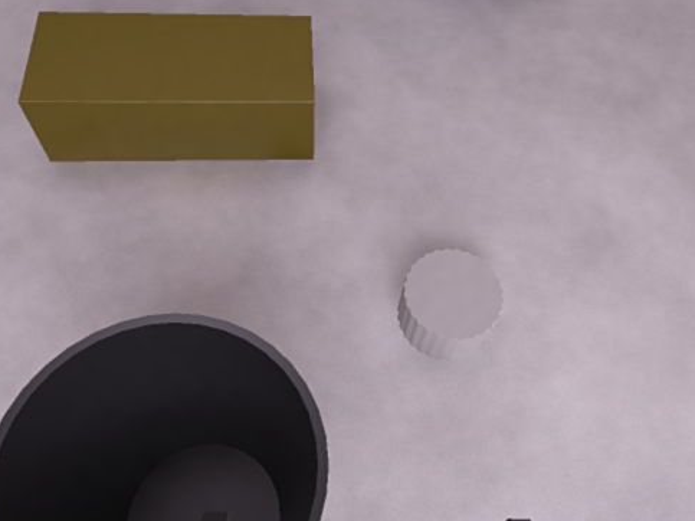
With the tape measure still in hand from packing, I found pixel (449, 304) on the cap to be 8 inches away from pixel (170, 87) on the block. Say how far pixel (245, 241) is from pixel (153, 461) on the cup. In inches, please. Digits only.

5

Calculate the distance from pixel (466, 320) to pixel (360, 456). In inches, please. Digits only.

4

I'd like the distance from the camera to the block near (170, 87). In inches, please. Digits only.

16

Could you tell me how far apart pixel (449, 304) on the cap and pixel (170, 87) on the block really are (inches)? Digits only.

8

